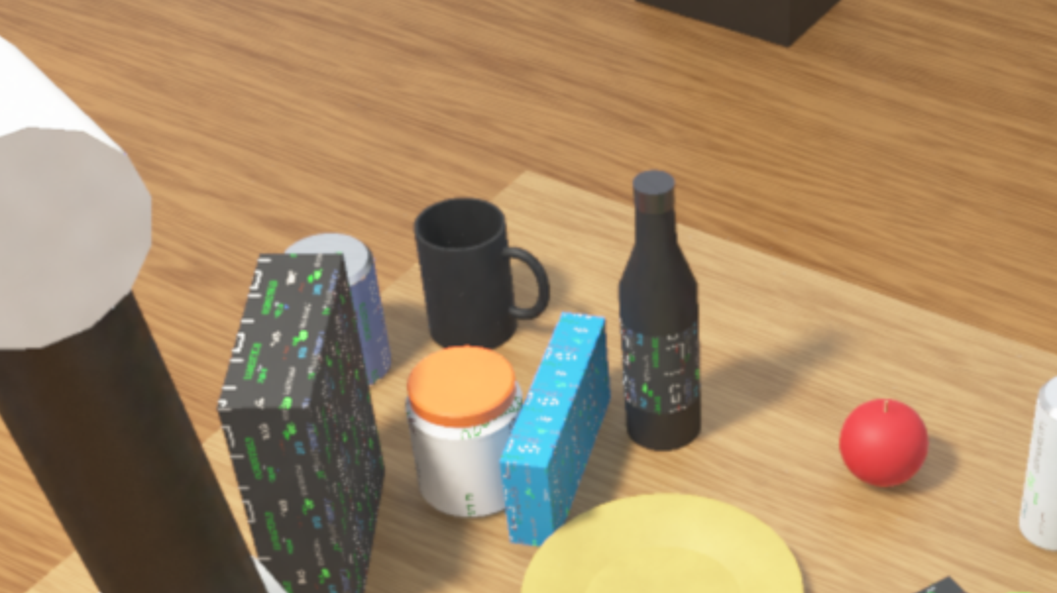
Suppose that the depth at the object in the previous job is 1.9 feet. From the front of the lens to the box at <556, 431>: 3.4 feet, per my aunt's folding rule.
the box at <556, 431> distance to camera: 3.4 feet
